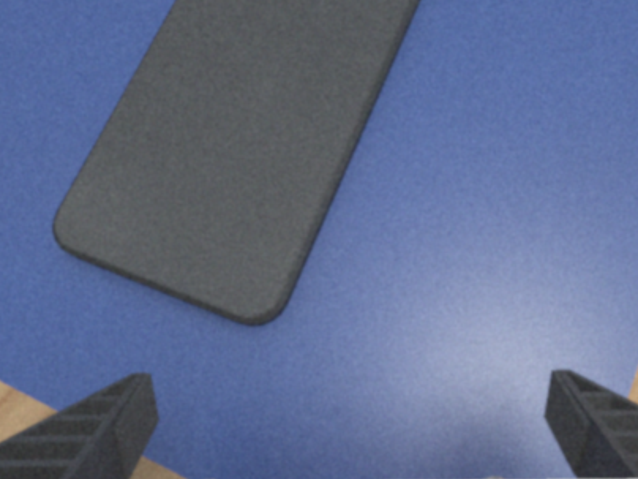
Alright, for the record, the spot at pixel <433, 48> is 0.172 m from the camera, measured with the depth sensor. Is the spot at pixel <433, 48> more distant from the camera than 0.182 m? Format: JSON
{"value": false}
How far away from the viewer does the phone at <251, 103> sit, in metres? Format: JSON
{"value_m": 0.163}
